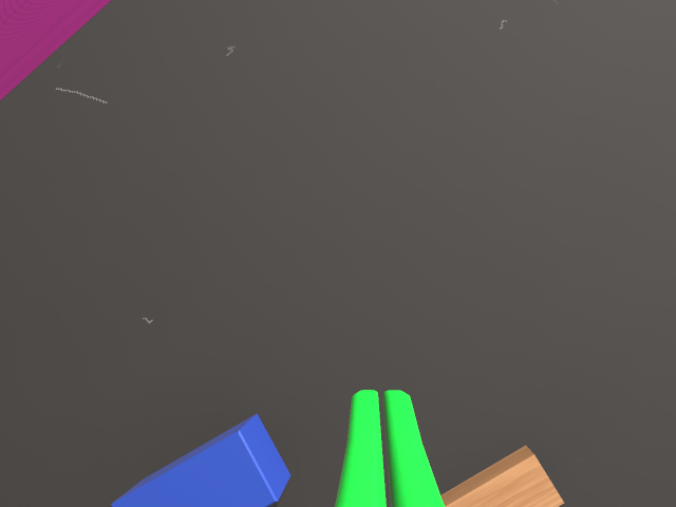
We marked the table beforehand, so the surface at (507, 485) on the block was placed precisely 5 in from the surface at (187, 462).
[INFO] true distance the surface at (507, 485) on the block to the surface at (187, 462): 5 in
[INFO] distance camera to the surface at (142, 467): 10 in
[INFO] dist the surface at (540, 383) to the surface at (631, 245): 3 in
